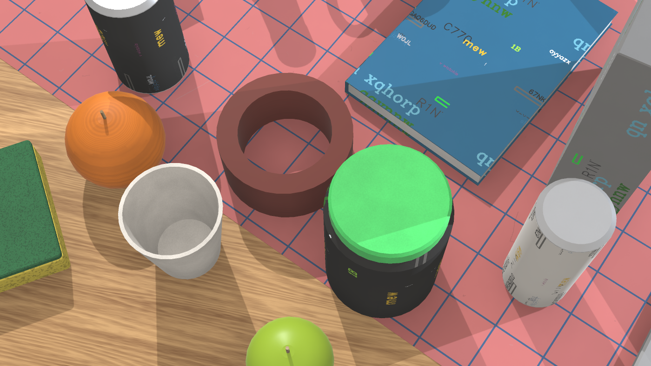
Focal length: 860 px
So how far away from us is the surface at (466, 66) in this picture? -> The camera is 29.4 inches from the surface at (466, 66).
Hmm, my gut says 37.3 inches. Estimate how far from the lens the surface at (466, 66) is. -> 29.4 inches from the camera.
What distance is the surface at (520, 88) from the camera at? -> I'd estimate 29 inches.
